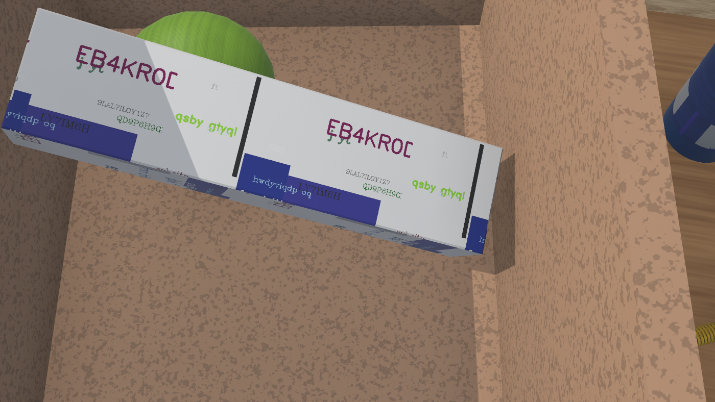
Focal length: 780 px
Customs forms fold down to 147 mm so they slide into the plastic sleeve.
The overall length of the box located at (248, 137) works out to 201 mm.
